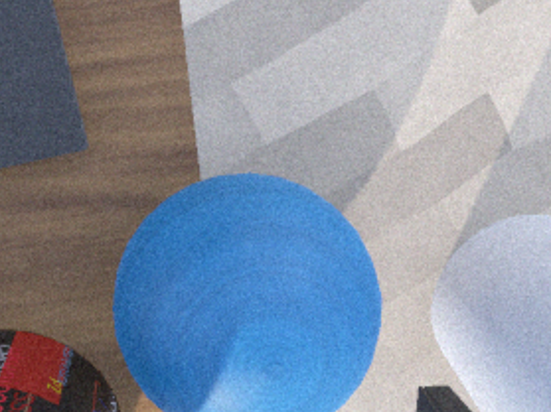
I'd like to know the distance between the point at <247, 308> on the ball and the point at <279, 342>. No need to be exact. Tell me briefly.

approx 1 centimetre

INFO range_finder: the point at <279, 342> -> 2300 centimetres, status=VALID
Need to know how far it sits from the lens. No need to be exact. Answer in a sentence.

About 13 centimetres, going by the photo. Is 2300 centimetres a typo?

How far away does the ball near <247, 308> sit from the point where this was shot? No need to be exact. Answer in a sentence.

The camera is 13 centimetres from the ball near <247, 308>.

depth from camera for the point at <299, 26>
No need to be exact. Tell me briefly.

Roughly 18 centimetres.

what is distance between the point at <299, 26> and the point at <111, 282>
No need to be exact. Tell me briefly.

Just about 9 centimetres.

